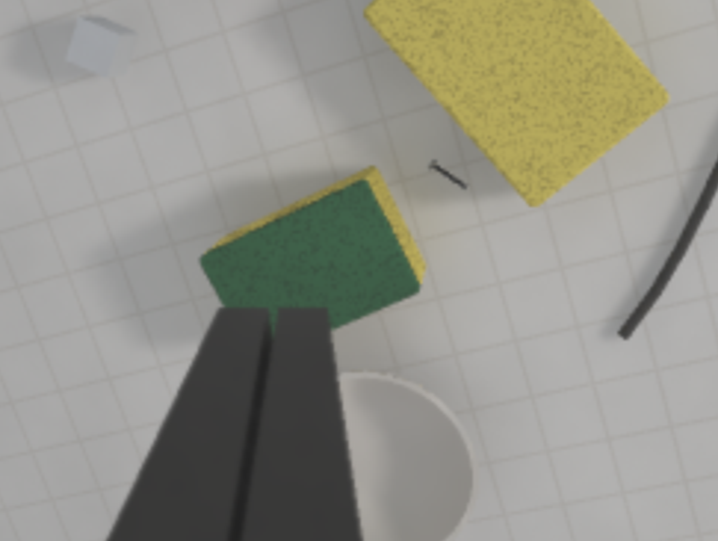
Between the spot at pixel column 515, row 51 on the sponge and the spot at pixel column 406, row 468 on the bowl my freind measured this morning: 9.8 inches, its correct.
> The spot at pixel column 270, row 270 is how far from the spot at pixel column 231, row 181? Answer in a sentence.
A string stretched from the spot at pixel column 231, row 181 to the spot at pixel column 270, row 270 would measure 2.5 inches.
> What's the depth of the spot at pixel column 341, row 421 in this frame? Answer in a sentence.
In camera coordinates, the spot at pixel column 341, row 421 has a depth of 3.4 inches.
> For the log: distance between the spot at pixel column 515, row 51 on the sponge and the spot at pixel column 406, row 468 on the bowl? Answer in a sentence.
The distance from the spot at pixel column 515, row 51 on the sponge to the spot at pixel column 406, row 468 on the bowl is 9.8 inches.
